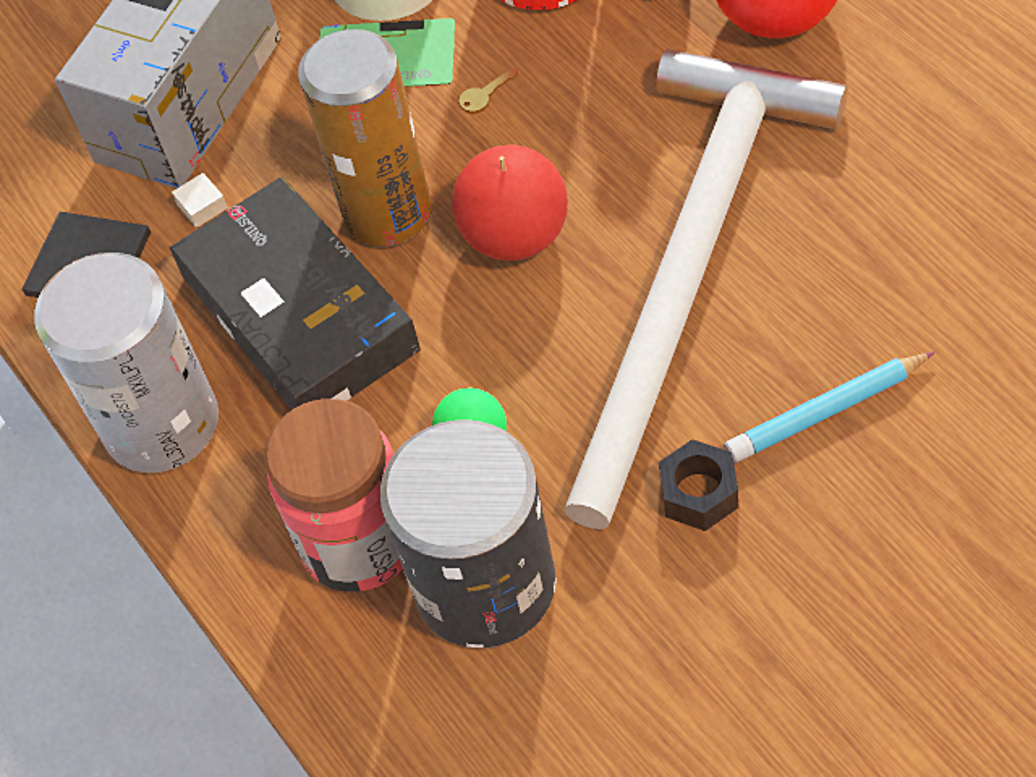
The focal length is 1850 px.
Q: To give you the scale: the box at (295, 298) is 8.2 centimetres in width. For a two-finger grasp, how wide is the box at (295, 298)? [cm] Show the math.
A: Real span ≈ 8.2 cm (as stated)
Answer: 8.2 cm
